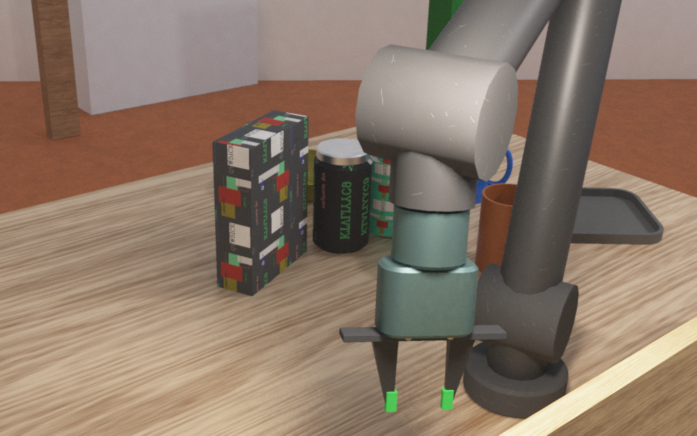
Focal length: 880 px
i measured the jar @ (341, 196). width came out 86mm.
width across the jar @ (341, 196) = 86mm
